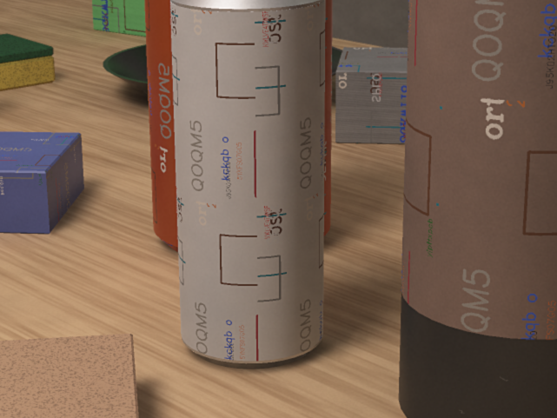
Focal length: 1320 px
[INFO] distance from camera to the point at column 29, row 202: 61 cm
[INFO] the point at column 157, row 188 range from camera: 58 cm
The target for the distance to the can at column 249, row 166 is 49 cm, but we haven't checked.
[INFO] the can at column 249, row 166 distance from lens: 45 cm
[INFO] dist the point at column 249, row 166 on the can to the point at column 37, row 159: 21 cm
